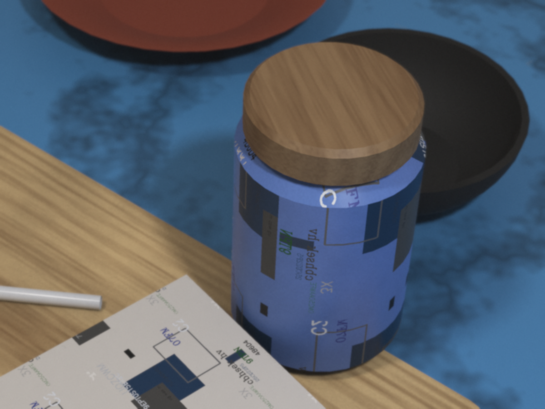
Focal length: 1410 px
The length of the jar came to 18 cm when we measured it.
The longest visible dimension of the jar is 18 cm.
